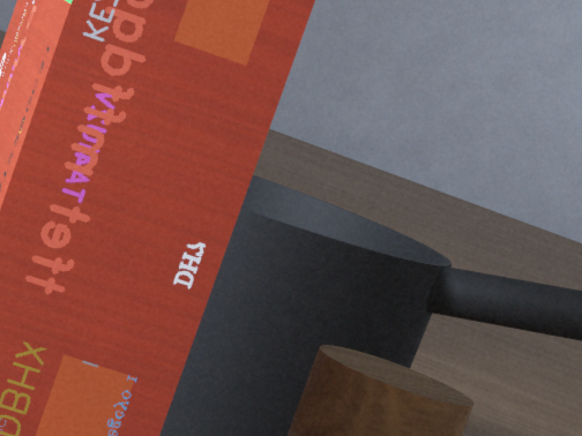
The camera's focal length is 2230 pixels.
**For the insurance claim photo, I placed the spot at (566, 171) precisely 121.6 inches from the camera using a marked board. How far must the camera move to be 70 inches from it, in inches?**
51.6 inches

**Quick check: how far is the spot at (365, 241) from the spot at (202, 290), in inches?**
15.2 inches

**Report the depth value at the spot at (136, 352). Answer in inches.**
21.5 inches

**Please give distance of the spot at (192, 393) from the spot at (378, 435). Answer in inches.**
5.8 inches

